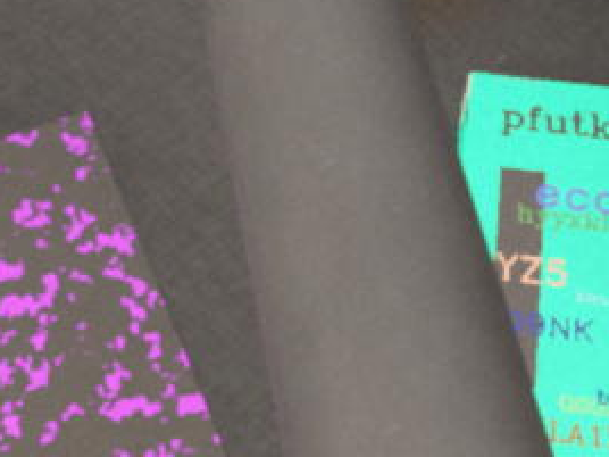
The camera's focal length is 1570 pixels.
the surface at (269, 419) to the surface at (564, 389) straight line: 11.6 centimeters
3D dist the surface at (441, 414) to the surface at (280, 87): 8 centimeters
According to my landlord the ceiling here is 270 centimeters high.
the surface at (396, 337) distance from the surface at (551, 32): 46.7 centimeters
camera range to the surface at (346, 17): 31.2 centimeters
